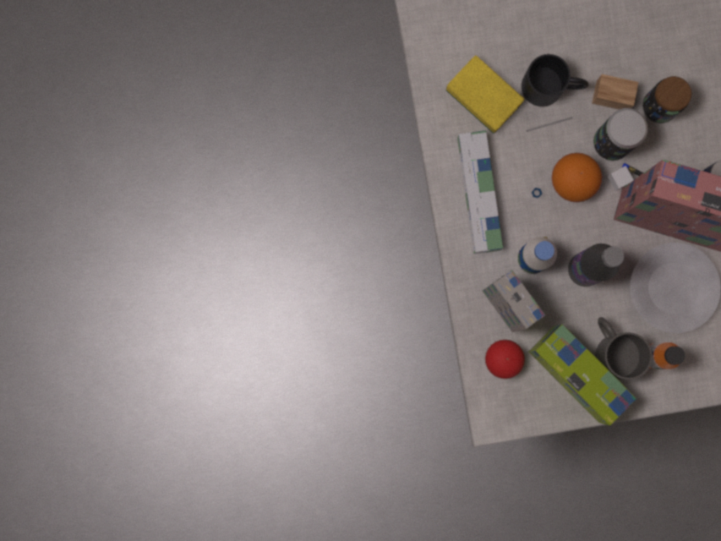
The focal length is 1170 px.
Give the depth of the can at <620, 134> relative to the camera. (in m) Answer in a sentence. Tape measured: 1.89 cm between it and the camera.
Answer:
Roughly 1.89 metres. The 1.89 cm figure must have the wrong number or unit.
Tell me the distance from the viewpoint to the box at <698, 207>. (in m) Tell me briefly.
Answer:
About 1.72 metres.
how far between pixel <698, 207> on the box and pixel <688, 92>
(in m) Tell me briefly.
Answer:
Approximately 0.28 metres.
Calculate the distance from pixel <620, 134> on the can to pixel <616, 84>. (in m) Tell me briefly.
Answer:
approx 0.13 metres
